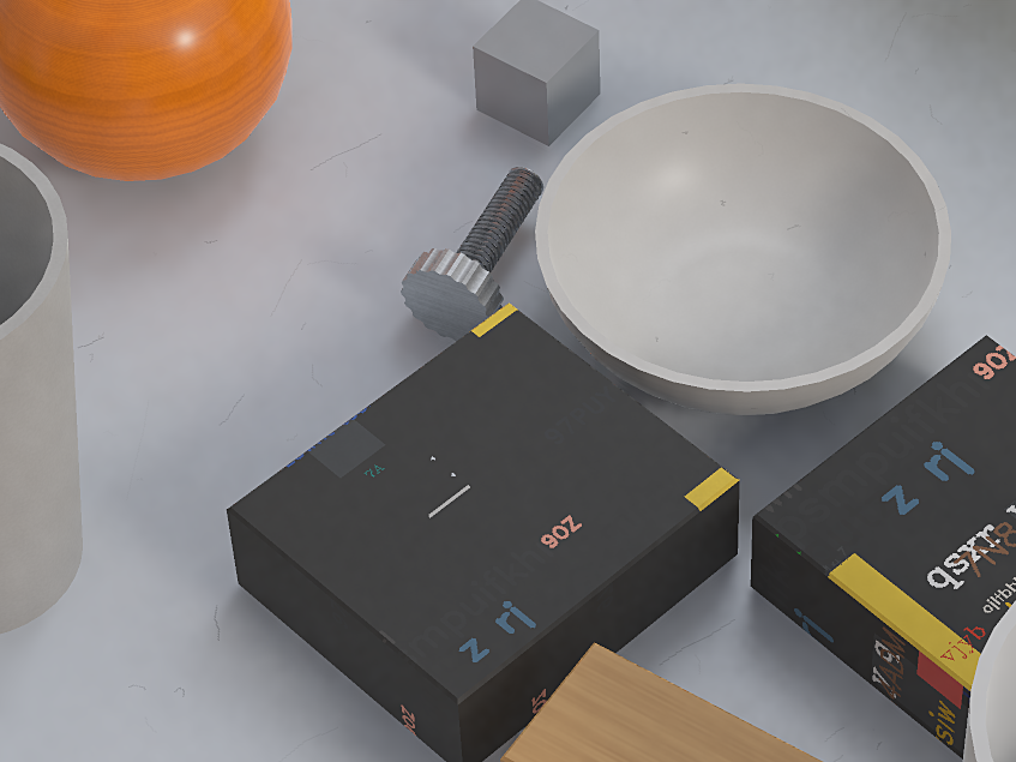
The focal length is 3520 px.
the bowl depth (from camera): 87.9 cm.
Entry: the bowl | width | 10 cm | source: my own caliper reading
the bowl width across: 10 cm.
